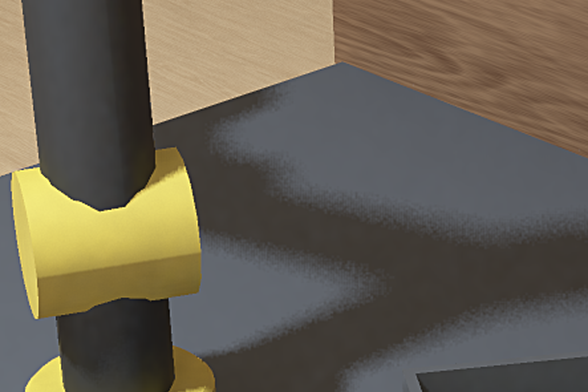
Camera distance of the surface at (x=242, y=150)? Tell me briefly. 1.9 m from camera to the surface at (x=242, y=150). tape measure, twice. The distance from the camera to the surface at (x=242, y=150) is 1.9 m.
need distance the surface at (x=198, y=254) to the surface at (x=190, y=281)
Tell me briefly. The Euclidean distance from the surface at (x=198, y=254) to the surface at (x=190, y=281) measures 0.02 m.
